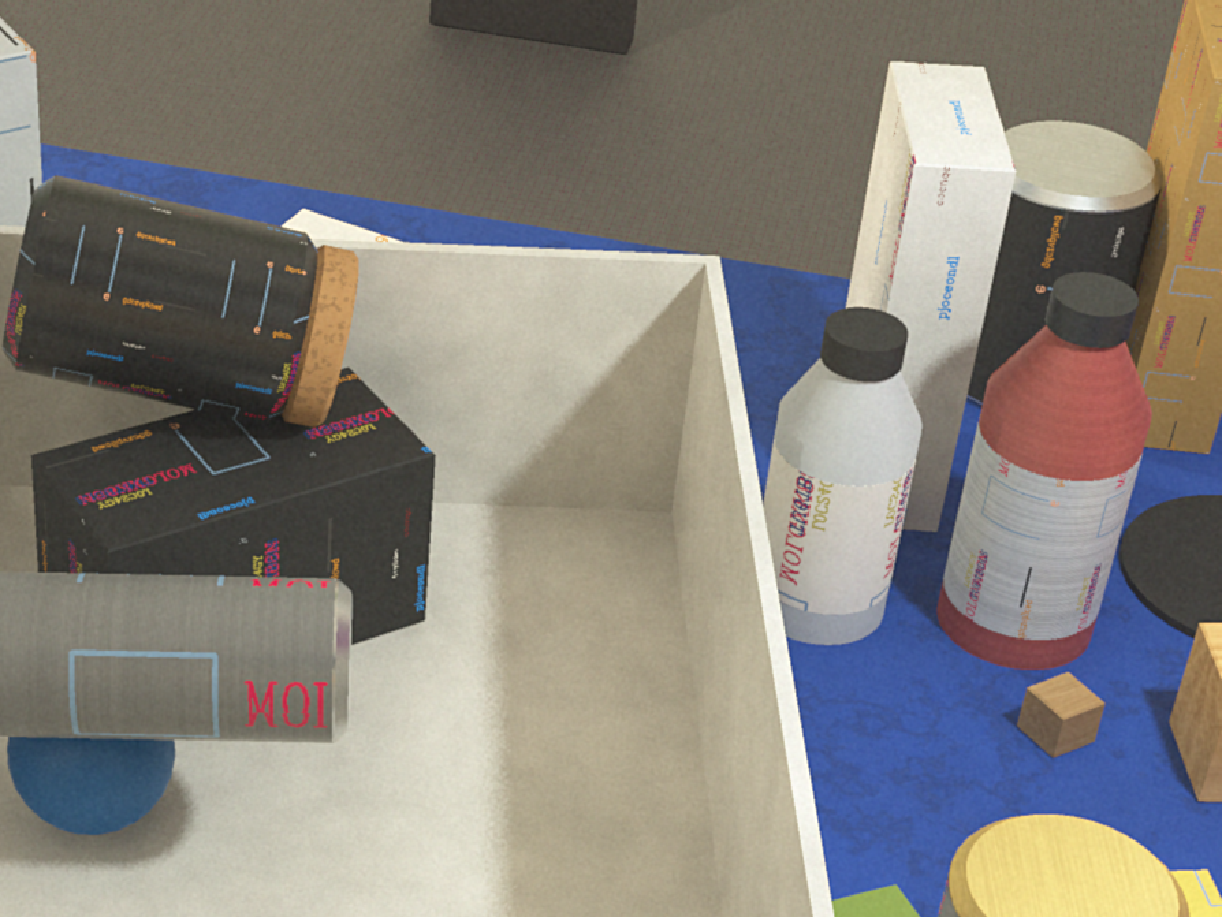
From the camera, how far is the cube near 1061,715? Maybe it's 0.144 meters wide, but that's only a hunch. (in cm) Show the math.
Real size ≈ 3.1 cm
Opposite edges: (1029, 687), (1091, 741)
Apparent size = √((1091 − 1029)² + (741 − 687)²) = 82 px
Focal length ≈ 2520 px
Depth = focal length × real size ÷ apparent size = 2520 × 3.1 ÷ 82 = 95.3 cm
